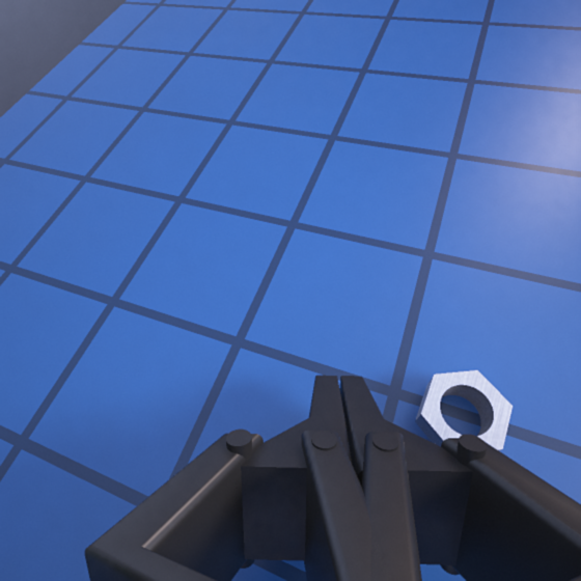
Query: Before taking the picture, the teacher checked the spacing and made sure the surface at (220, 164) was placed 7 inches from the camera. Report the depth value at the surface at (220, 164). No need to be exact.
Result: It's 7 inches away.
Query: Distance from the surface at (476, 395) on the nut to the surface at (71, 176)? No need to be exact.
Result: 8 inches
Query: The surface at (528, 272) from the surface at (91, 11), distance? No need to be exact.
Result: It comes to 110 inches.
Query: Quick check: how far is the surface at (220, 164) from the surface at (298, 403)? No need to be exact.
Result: I get 5 inches.
